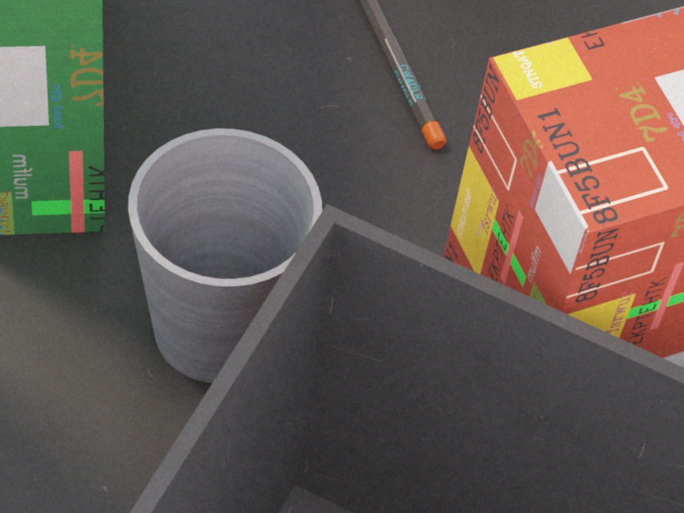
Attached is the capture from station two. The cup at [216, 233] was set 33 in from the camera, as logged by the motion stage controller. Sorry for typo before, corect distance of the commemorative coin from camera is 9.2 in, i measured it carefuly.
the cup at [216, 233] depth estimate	33 in
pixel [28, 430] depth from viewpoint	32 in
